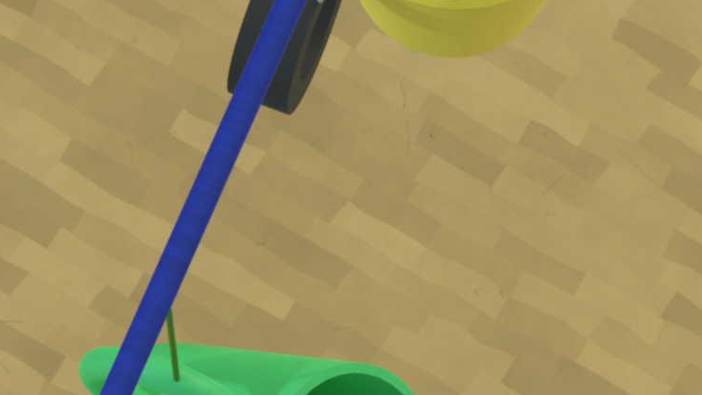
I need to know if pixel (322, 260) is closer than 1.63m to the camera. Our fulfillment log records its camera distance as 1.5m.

Yes

